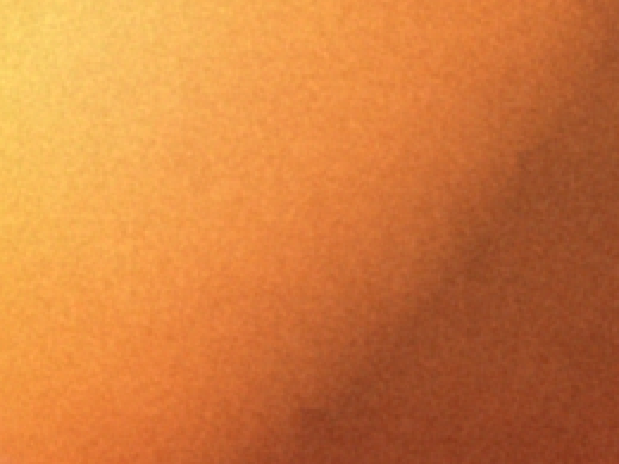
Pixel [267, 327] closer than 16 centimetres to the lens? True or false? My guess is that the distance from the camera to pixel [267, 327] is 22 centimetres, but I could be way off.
False
